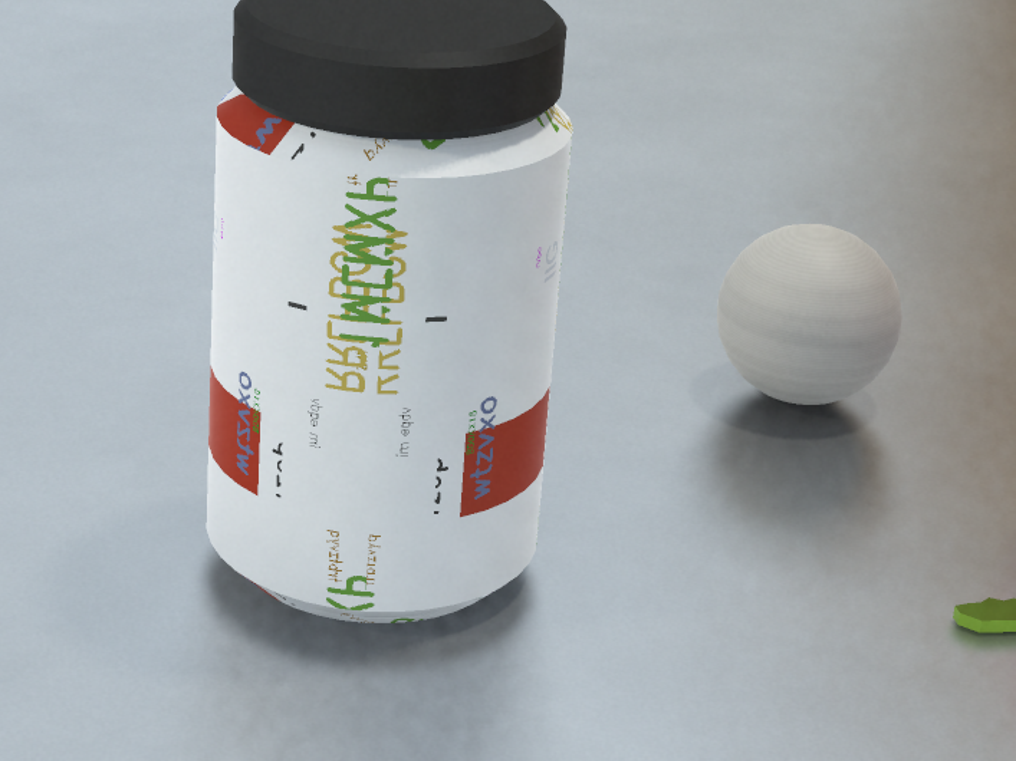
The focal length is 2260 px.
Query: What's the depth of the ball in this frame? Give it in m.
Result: Seen from the camera, the ball lies at a depth of 0.477 m.
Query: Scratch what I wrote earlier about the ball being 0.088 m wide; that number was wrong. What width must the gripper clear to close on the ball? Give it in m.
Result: Measured across, the ball comes to 0.039 m.
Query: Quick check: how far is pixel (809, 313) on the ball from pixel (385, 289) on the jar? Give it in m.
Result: The vector from pixel (809, 313) on the ball to pixel (385, 289) on the jar has a length of 0.137 m.
